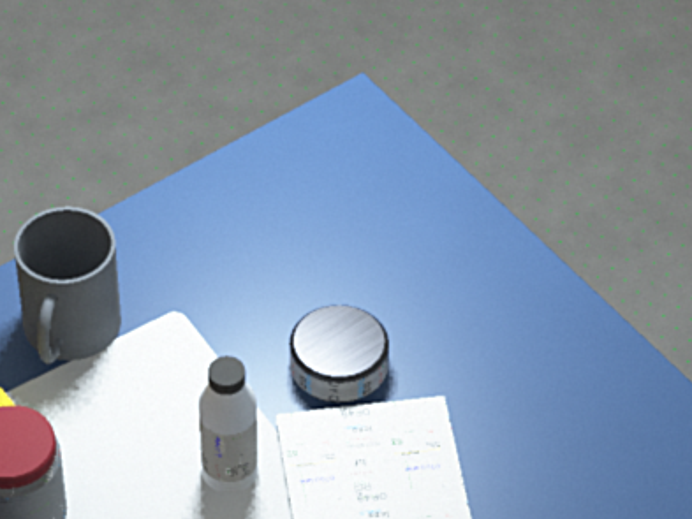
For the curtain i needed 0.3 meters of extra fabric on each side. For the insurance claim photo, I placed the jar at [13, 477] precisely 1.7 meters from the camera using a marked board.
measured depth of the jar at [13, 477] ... 1.7 meters
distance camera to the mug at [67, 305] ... 1.8 meters
